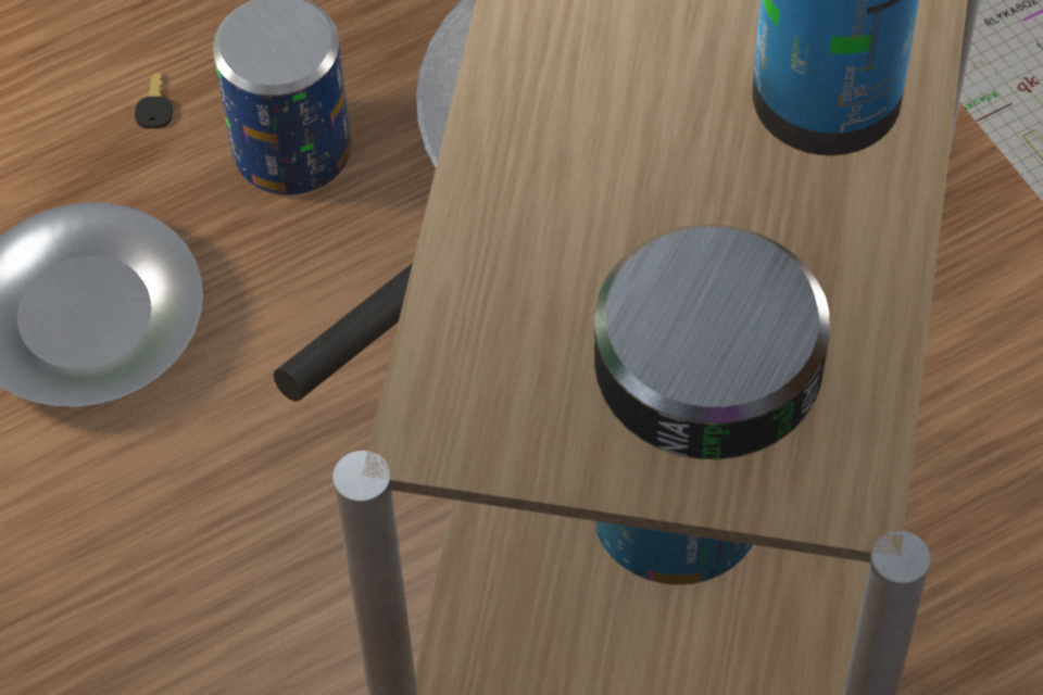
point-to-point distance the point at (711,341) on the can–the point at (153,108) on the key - 31.2 in
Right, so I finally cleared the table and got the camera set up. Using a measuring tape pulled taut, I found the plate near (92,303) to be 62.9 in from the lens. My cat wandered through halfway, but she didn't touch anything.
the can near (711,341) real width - 3.3 in
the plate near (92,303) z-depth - 62.9 in
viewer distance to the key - 65.9 in
